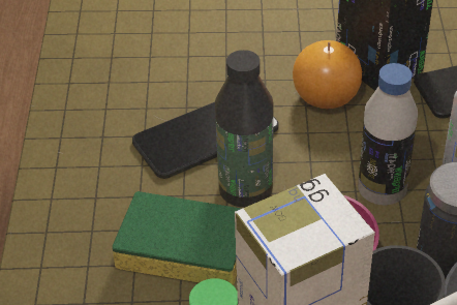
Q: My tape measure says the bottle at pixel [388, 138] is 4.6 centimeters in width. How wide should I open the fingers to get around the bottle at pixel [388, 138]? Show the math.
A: Physical size: about 4.6 cm (your figure)
So the width is 4.6 cm.
